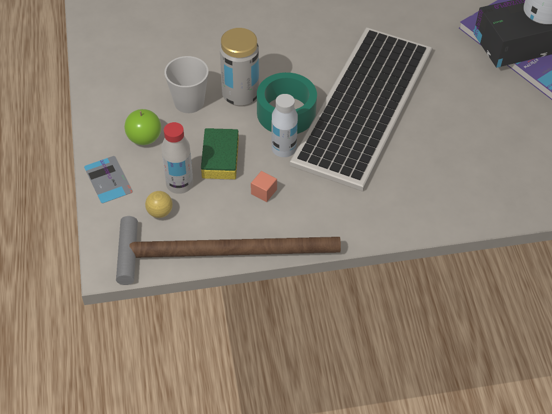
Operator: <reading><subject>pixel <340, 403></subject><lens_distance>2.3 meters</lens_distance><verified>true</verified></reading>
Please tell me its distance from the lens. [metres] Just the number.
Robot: 2.3
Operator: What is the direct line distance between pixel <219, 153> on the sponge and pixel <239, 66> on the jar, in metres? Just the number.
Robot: 0.15
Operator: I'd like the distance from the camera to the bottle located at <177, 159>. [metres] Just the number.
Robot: 1.5
